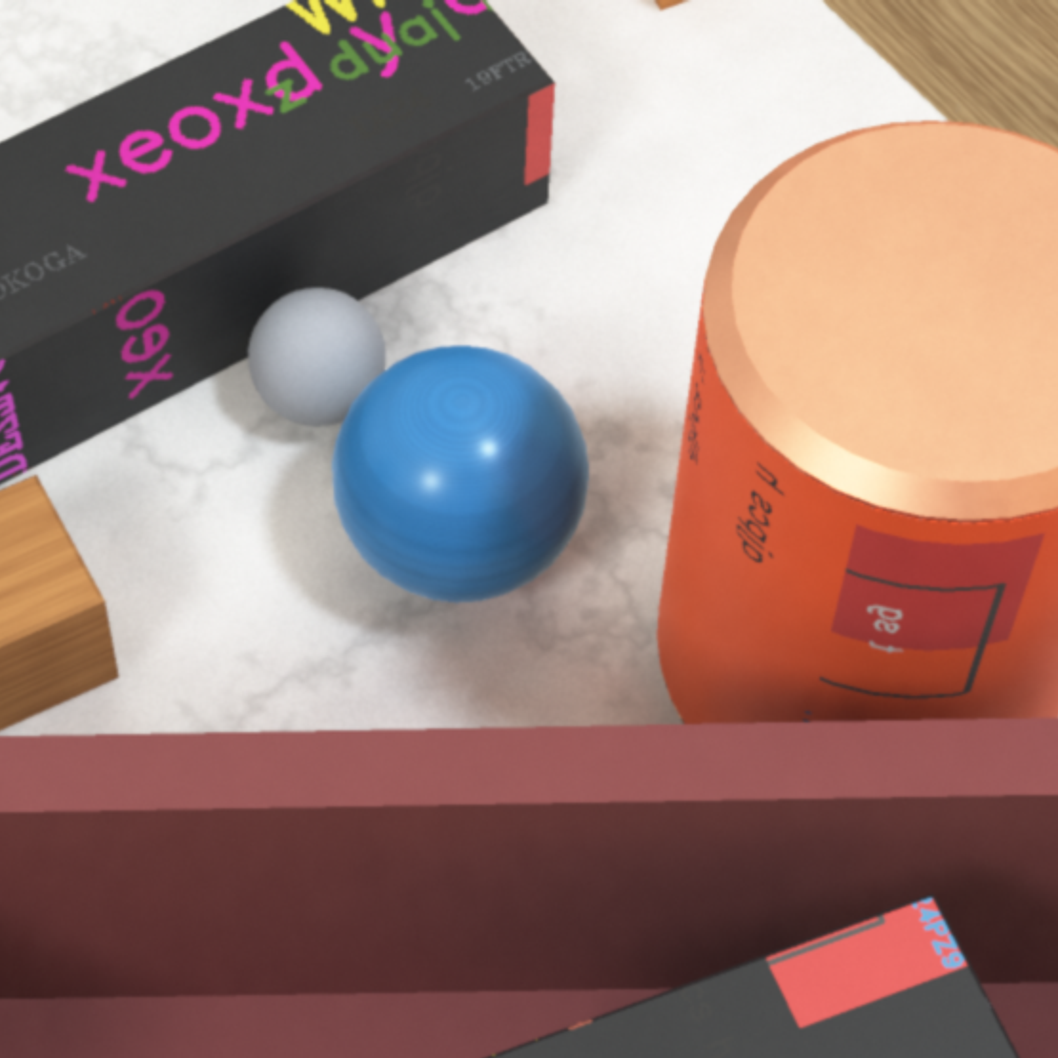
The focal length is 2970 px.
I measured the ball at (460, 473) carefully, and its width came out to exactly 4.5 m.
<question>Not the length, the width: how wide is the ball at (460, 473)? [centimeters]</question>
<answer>That 4.5 m doesn't fit this picture. I'd estimate 4.5 centimetres.</answer>
